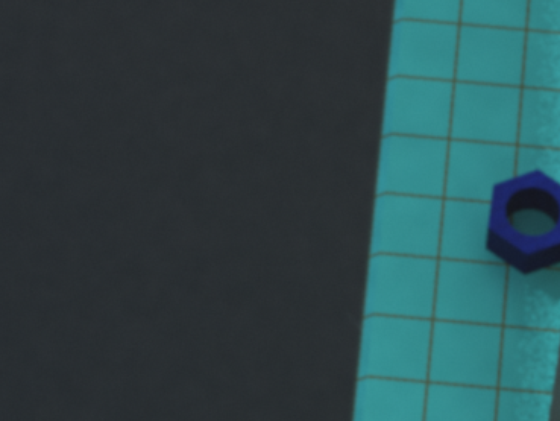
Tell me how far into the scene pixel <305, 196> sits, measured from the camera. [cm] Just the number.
166.7
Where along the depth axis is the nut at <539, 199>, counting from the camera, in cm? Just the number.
71.7
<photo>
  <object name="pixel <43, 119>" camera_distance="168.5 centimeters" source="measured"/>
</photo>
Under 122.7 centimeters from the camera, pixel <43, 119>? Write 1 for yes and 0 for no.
0
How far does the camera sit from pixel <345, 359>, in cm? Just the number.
162.7
